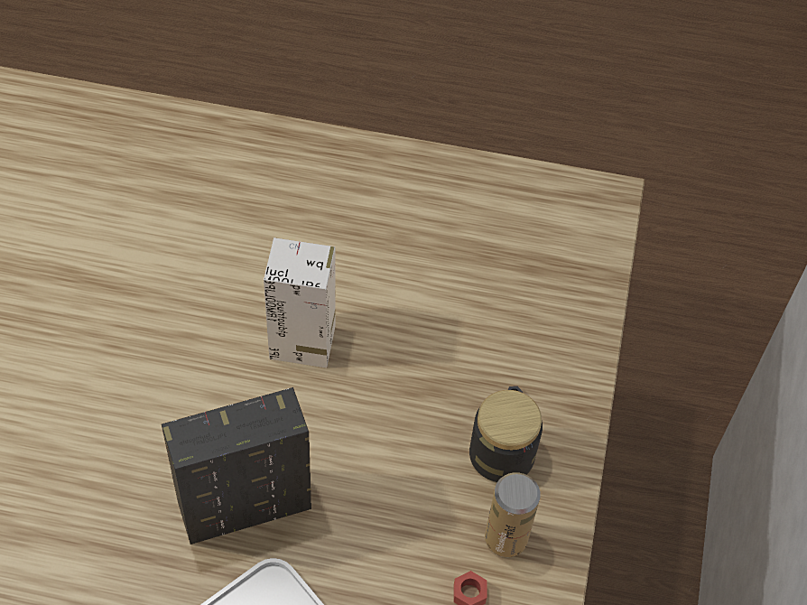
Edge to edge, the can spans 5 centimeters.
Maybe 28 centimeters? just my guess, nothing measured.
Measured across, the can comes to 5 centimeters.
